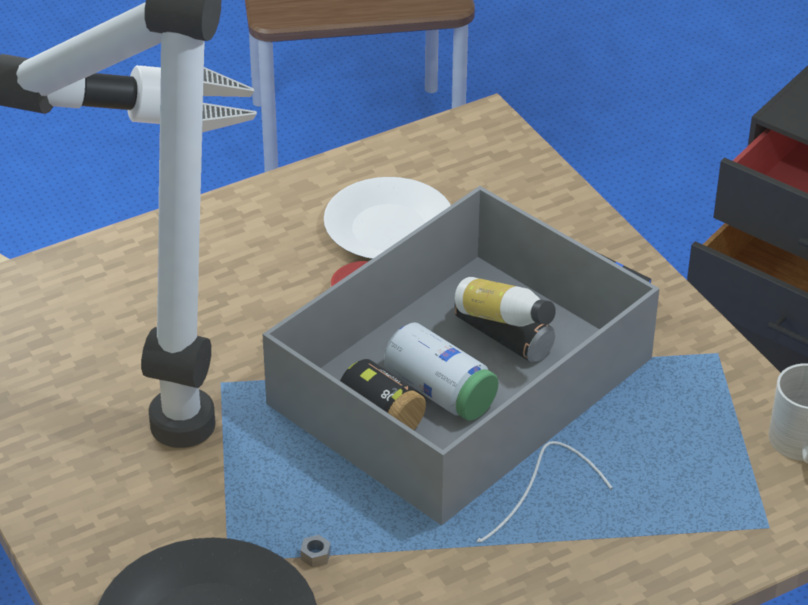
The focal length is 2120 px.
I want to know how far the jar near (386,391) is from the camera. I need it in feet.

Approx. 8.5 feet

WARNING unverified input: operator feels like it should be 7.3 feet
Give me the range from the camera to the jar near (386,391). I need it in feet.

Approx. 8.5 feet

